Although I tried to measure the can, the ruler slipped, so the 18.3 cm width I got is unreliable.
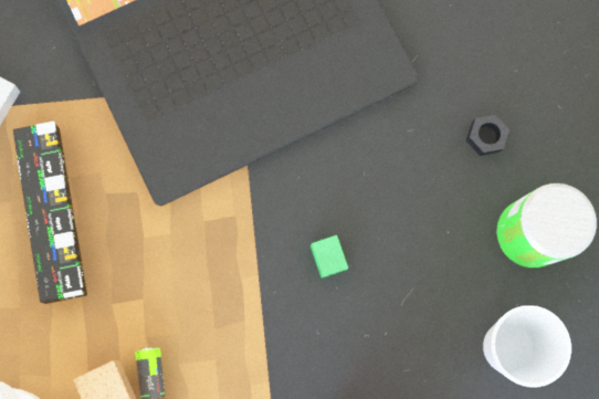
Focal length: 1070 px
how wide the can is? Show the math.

Distance: about 104.5 cm
Edge pixels: (530, 193), (563, 259)
Span in the image = sqrt((563 - 530)^2 + (259 - 193)^2) = 74 px
Physical span = distance * span in the image / focal length = 104.5 * 74 / 1070 = 7.2 cm
